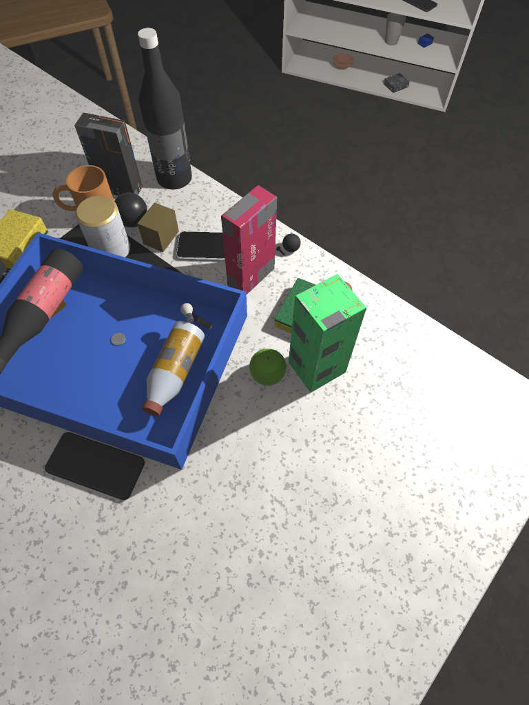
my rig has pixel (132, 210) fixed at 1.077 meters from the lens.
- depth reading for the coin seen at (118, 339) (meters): 0.989
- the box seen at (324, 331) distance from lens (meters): 0.755
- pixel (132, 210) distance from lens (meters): 1.077
